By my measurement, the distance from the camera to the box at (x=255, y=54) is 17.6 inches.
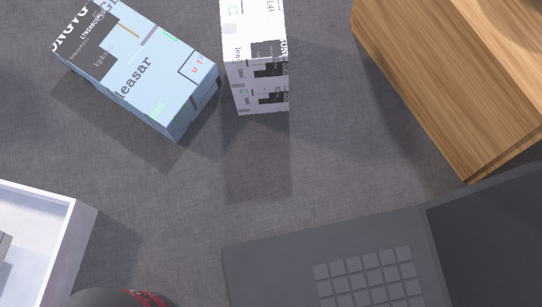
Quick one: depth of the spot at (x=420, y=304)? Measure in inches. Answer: 20.2 inches
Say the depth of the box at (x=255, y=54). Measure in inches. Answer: 17.6 inches
